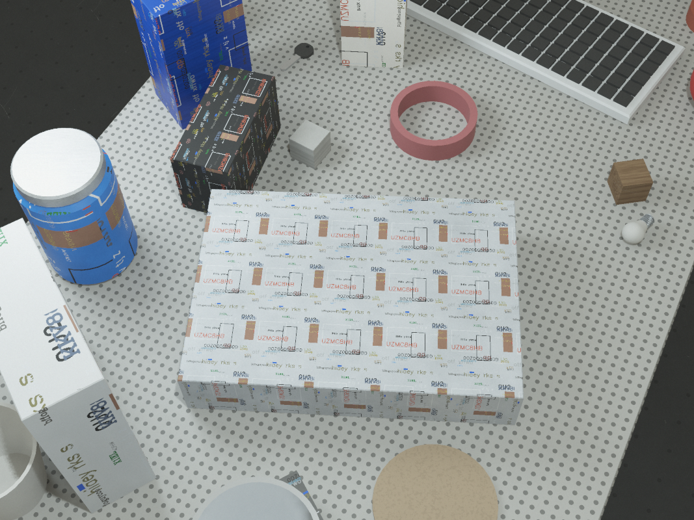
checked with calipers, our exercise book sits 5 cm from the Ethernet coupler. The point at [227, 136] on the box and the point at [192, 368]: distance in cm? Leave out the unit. 23.8
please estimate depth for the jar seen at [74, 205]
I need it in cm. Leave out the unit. 80.4
